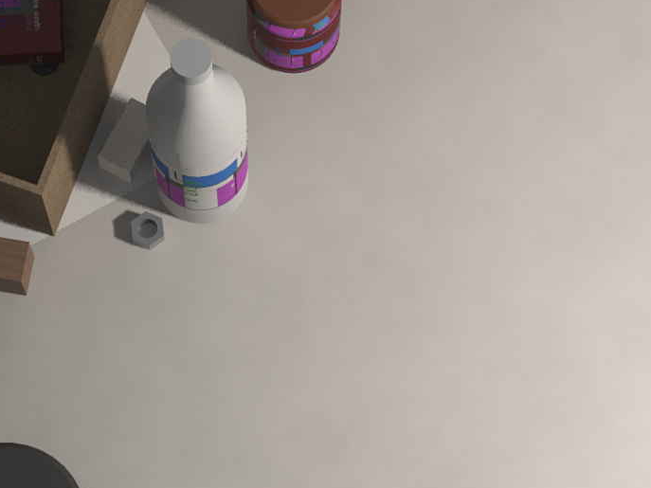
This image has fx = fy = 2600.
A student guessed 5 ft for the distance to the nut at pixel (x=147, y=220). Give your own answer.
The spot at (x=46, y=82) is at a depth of 7 ft.
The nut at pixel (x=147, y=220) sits 7 ft from the camera.
